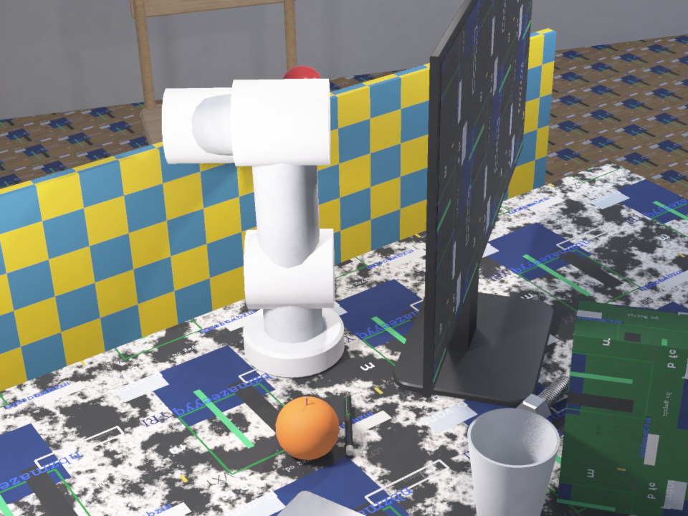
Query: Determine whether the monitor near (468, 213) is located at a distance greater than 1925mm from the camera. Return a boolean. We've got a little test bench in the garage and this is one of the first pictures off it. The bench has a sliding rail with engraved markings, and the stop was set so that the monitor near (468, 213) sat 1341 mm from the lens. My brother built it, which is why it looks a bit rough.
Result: False
